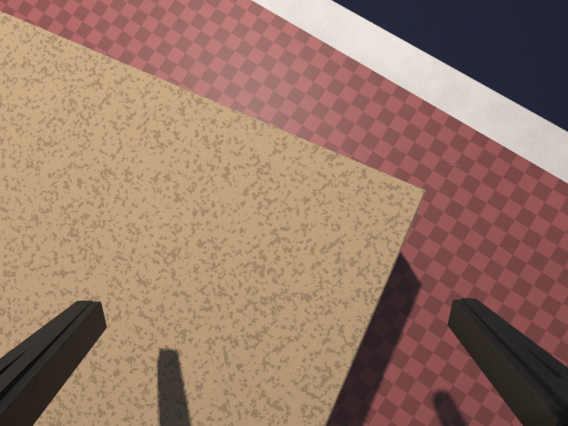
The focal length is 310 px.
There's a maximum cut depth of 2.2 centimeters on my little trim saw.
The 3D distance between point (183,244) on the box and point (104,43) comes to 18.2 centimeters.
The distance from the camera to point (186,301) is 11.6 centimeters.
